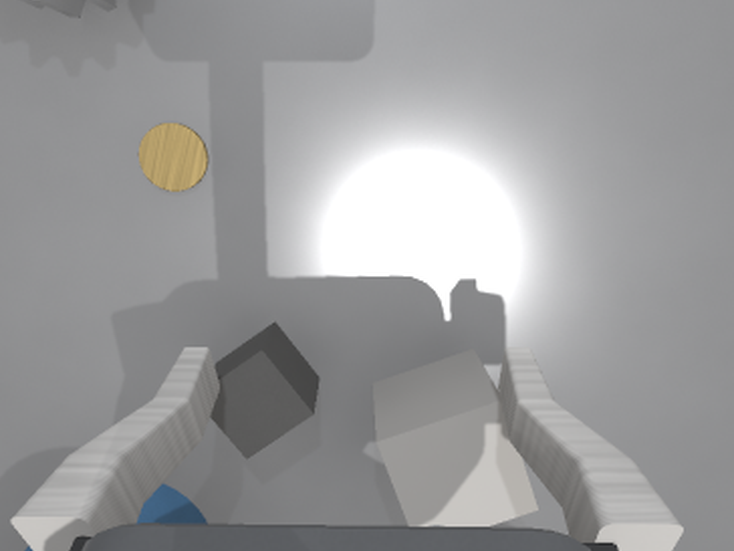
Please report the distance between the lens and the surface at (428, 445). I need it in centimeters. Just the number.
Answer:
14.6
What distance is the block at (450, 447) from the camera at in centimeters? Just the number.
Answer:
14.6
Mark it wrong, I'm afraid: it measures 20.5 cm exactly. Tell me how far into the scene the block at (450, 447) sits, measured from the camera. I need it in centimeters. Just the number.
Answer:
20.5
